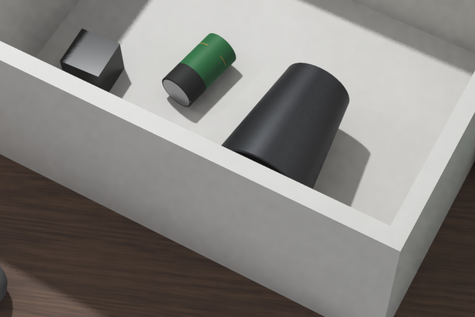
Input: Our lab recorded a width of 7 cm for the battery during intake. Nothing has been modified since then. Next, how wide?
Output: 7 cm.
